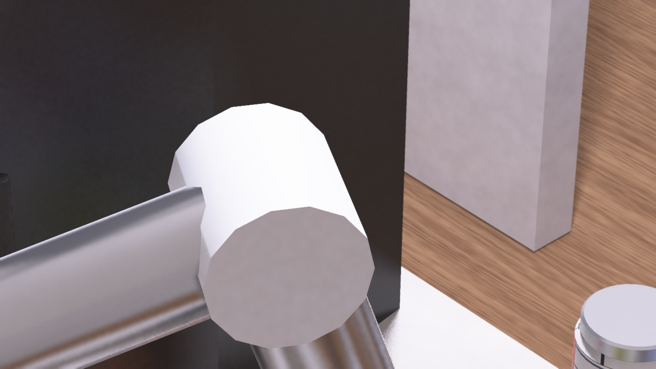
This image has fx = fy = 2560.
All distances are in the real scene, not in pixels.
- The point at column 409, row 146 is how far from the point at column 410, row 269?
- It comes to 25 cm.
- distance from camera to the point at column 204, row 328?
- Looks like 191 cm.
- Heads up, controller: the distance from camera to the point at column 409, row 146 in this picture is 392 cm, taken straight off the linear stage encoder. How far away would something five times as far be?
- That comes to 1960 cm.
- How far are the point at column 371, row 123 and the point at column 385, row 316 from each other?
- I get 21 cm.
